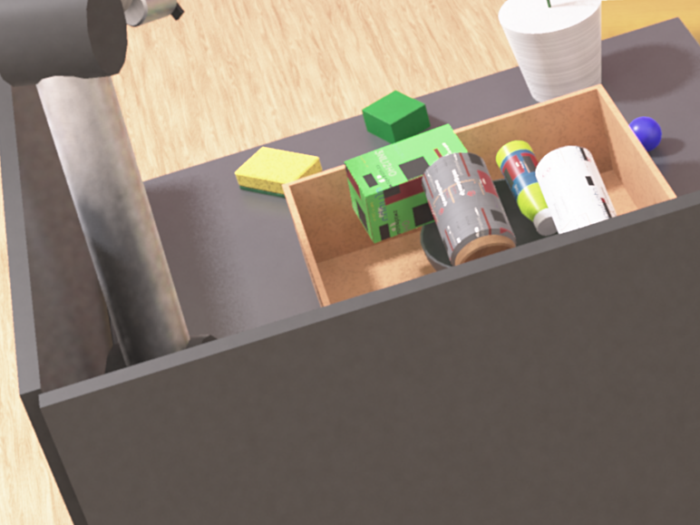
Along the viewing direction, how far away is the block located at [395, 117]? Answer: 8.8 ft.
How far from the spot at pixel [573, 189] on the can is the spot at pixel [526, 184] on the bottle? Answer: 0.3 ft.
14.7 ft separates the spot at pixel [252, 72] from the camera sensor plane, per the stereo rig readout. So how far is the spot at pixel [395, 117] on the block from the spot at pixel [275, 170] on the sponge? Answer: 0.6 ft.
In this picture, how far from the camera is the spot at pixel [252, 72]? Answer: 14.7 ft.
